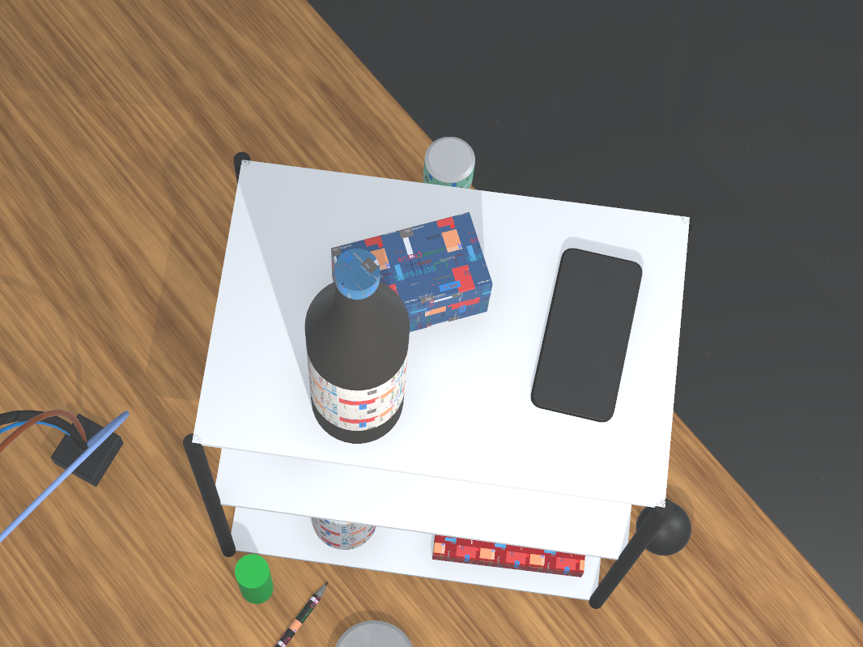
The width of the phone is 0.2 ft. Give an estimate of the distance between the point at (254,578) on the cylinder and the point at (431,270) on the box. 1.4 ft
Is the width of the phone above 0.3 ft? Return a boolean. false
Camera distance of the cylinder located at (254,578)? 5 ft
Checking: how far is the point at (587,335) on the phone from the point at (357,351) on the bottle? 0.8 ft
